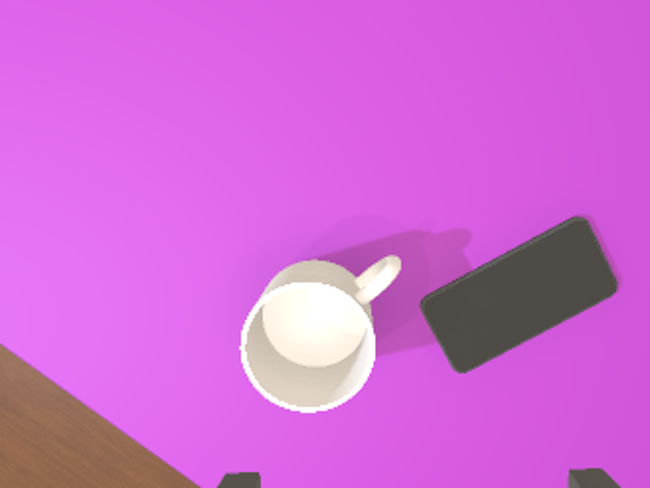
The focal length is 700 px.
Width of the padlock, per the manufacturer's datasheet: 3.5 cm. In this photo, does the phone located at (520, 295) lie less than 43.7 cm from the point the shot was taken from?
No.
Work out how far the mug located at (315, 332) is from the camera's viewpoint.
~53.8 cm.
